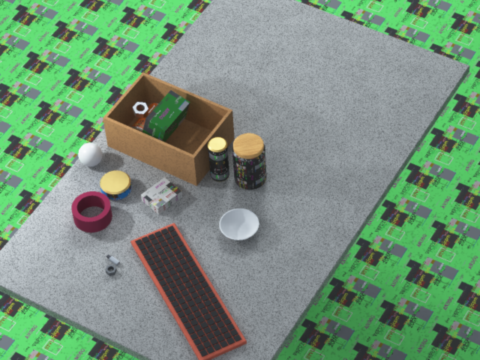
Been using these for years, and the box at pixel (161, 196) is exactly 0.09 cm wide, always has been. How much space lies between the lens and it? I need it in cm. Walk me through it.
0.09 cm can't be right, so I'll go by the picture.
Physical size ≈ 9.2 cm
Opposite edges: (148, 205), (174, 186)
Size in pixels = √((174 - 148)² + (205 - 186)²) = 32 px
Focal length ≈ 1510 px
Distance from the camera = focal length · physical size / size in pixels = 1510 · 9.2 / 32 = 434.1 cm
